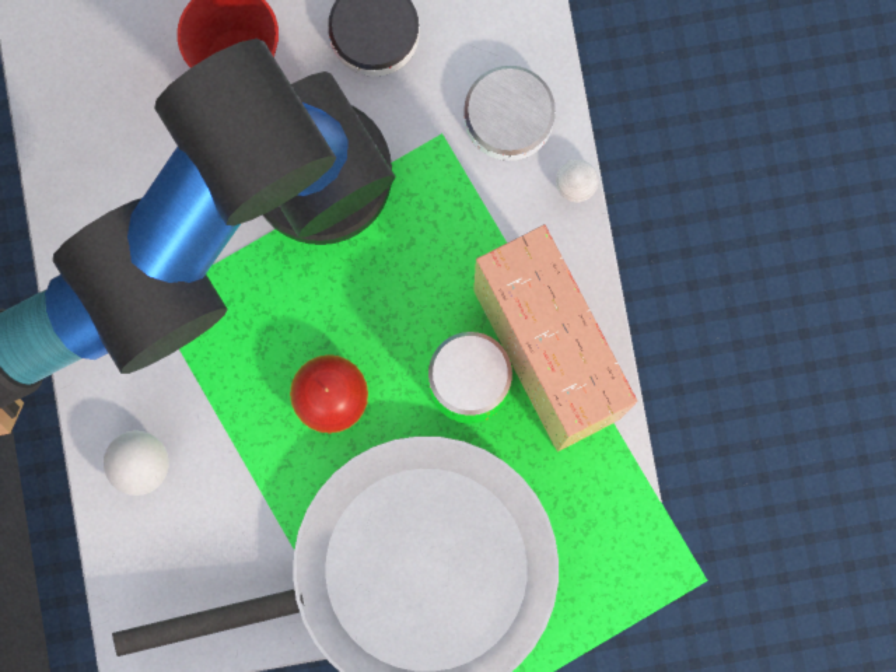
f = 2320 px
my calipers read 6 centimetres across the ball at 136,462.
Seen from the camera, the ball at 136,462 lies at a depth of 217 centimetres.
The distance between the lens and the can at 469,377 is 212 centimetres.
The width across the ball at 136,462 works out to 6 centimetres.
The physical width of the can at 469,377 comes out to 8 centimetres.
